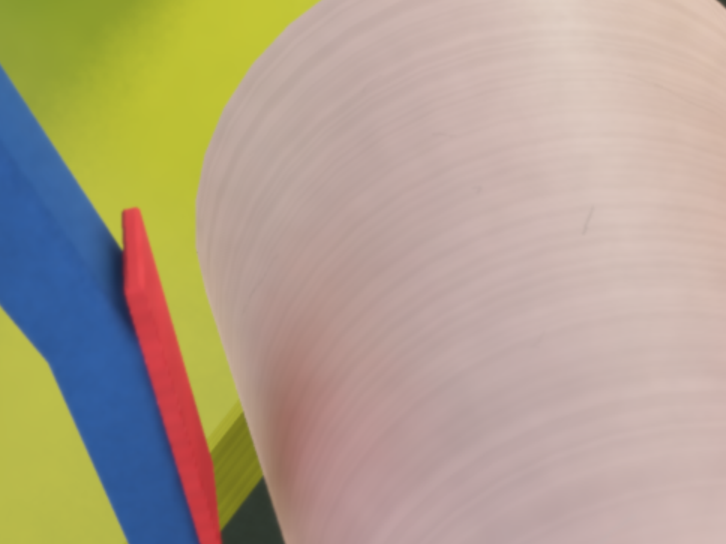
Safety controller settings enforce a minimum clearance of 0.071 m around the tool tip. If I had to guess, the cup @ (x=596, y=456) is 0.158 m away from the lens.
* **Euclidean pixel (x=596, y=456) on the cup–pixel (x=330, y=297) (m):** 0.04
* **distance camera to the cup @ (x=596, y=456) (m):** 0.155
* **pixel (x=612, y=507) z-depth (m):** 0.151
